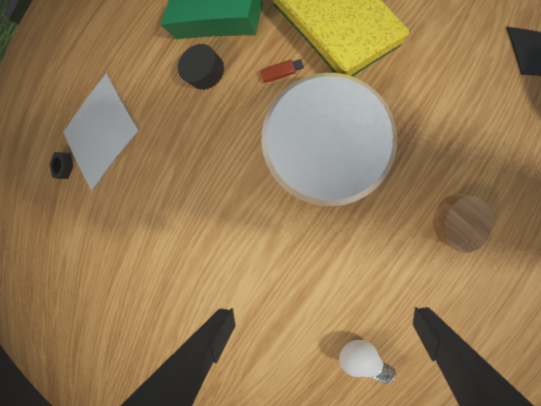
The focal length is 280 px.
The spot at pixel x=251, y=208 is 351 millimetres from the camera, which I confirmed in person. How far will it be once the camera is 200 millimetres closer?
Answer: It works out to 151 millimetres.
